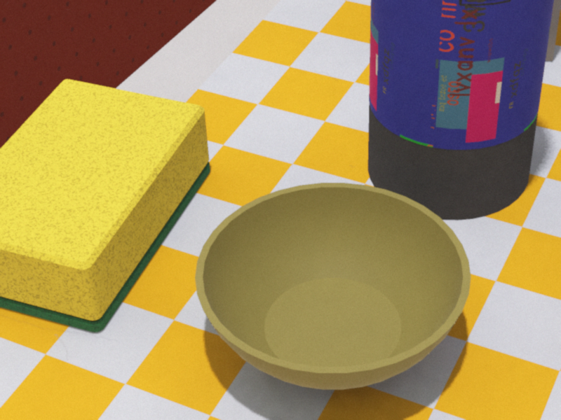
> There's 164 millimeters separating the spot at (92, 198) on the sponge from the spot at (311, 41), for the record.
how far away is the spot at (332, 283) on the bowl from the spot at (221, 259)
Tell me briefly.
I get 41 millimeters.
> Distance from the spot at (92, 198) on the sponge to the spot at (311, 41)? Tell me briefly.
Straight line: 164 millimeters.
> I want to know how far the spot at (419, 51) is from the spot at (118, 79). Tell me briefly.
I get 585 millimeters.
